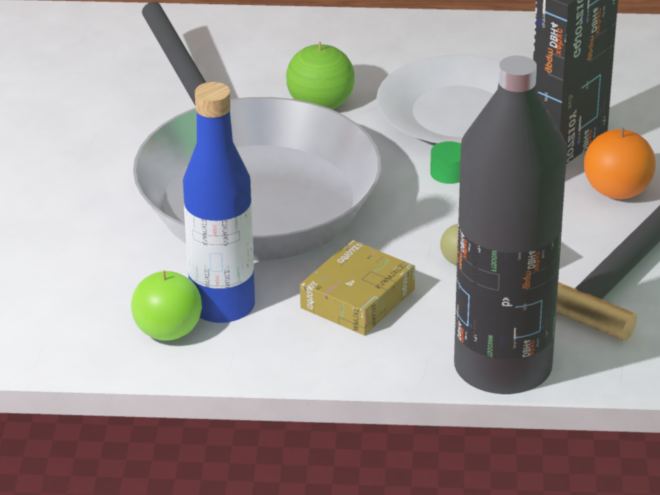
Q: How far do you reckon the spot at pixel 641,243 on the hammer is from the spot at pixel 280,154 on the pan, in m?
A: 0.39 meters
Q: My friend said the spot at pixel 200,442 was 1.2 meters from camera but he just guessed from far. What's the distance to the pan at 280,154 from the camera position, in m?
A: 2.22 meters
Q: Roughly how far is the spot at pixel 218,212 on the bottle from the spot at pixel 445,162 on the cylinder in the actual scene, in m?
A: 0.32 meters
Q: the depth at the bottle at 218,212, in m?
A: 1.94 meters
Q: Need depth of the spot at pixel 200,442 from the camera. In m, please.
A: 2.83 meters
